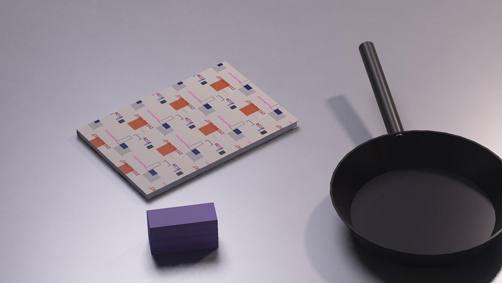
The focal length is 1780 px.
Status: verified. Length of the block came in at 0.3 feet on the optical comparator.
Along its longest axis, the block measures 0.3 feet.
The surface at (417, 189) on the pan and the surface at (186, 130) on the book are 1.1 feet apart.
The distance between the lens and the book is 8.4 feet.
